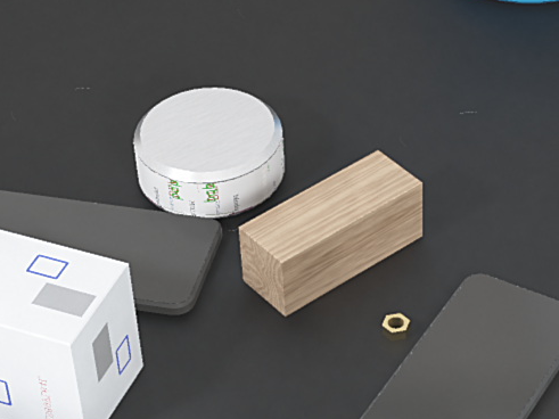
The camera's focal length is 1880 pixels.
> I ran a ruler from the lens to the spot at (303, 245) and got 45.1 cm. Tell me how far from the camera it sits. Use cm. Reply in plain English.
No need to estimate: it's 45.1 cm.
